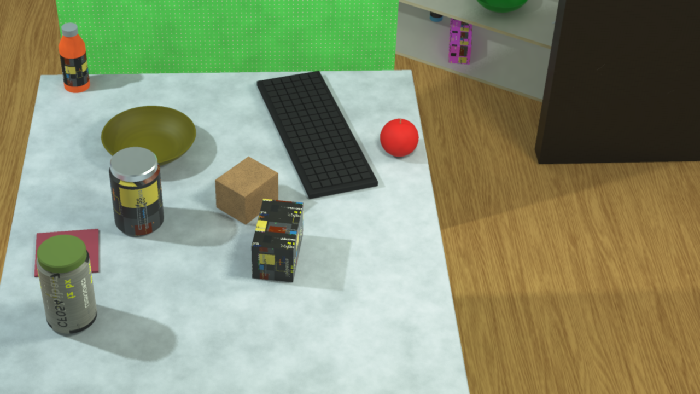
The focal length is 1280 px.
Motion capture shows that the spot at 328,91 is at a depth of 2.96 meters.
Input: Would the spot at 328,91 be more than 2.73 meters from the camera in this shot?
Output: Yes.
